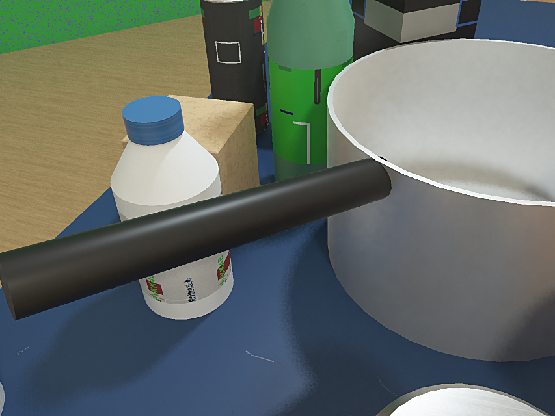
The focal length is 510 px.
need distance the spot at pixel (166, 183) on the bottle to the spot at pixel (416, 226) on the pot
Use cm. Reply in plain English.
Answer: roughly 12.9 centimetres
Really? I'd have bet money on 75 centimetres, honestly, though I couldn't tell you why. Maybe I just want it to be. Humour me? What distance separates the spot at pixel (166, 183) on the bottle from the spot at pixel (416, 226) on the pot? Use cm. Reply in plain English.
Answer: Close to 12.9 centimetres.
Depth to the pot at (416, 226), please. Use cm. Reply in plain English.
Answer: Around 24.9 centimetres.
